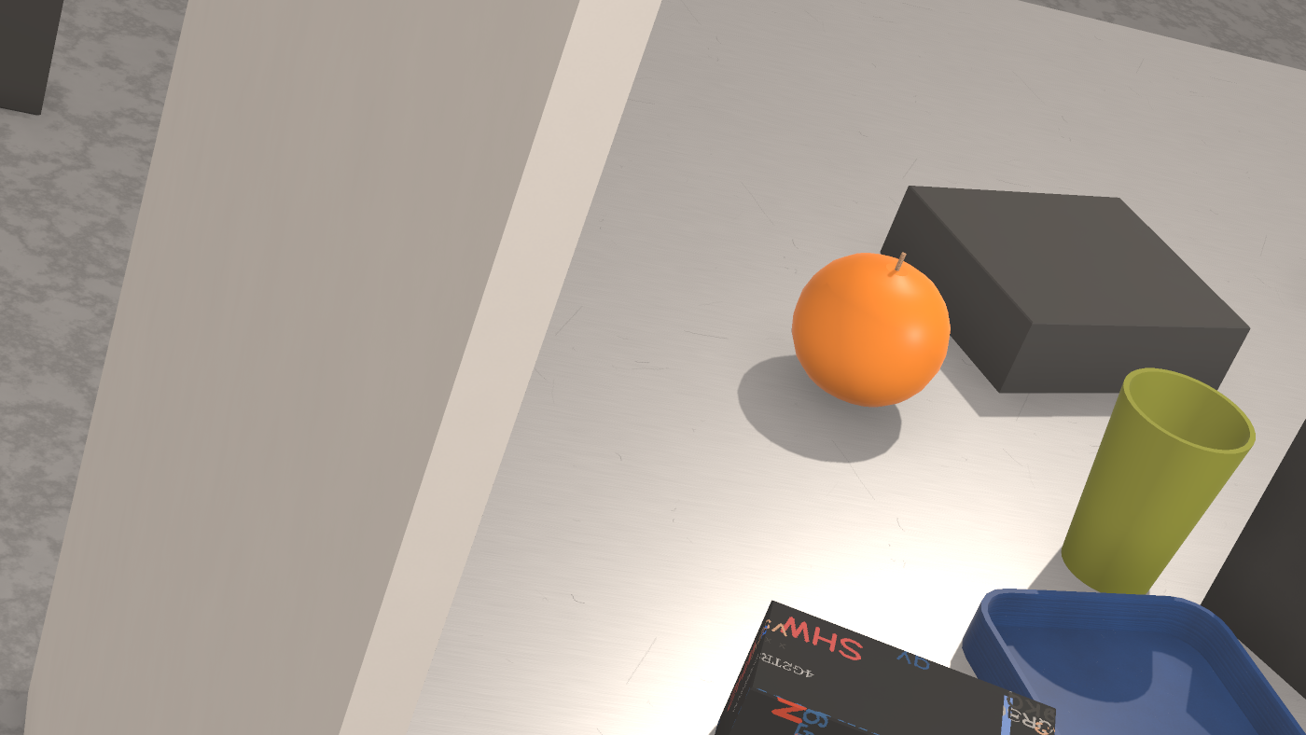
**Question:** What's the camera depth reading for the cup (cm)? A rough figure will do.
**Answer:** 112 centimetres

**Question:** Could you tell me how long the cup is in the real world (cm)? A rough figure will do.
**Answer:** 12 centimetres

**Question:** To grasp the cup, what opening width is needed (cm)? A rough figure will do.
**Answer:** 6 centimetres

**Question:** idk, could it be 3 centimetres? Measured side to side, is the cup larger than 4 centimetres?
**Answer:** Yes

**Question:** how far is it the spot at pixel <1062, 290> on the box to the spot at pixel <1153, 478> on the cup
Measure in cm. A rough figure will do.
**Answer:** 22 centimetres

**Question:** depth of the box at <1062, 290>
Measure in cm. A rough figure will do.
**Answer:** 133 centimetres

